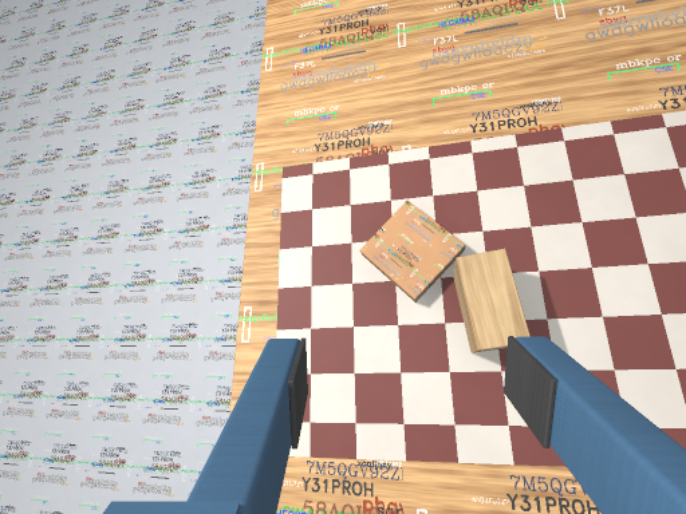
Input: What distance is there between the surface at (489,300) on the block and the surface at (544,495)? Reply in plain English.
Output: The distance from the surface at (489,300) on the block to the surface at (544,495) is 189 mm.
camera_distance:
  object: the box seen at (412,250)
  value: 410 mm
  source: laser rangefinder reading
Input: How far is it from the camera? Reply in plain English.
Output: The box seen at (412,250) has a depth from the camera of 410 mm.
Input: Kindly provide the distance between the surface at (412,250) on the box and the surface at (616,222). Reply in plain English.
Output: From the surface at (412,250) on the box to the surface at (616,222) it is 217 mm.
